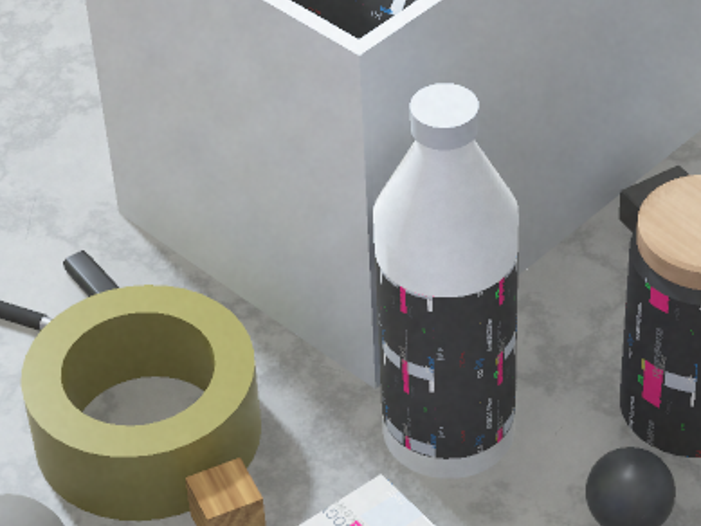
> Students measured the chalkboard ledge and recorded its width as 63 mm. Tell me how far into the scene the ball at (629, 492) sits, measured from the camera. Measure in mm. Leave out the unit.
1005
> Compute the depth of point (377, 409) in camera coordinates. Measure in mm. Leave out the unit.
1099
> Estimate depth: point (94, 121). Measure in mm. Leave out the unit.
1270
